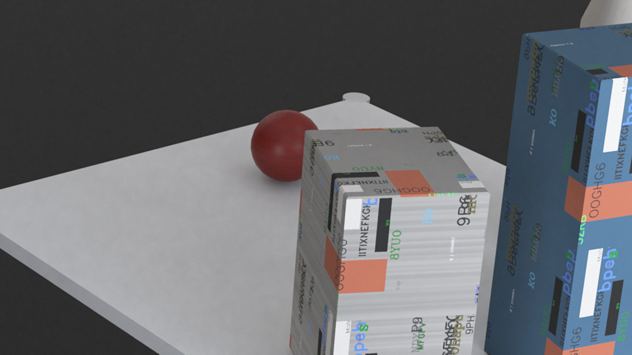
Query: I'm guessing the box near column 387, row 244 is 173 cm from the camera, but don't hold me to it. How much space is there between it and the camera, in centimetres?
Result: 81 cm
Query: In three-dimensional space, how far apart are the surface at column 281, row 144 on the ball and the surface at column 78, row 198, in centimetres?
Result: 12 cm
